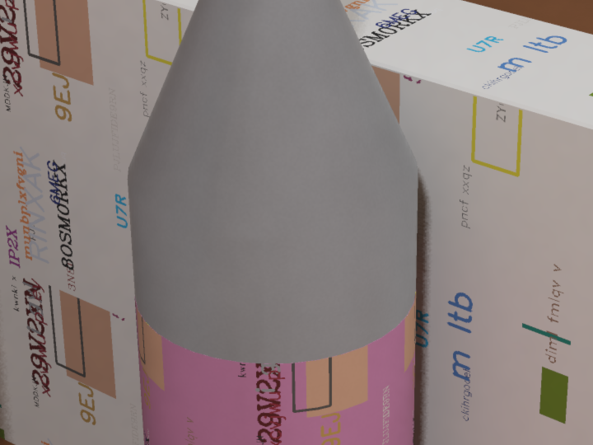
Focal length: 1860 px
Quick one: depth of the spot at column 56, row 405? About 67.3 cm.
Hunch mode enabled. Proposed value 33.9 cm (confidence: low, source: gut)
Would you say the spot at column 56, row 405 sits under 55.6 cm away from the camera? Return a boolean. False
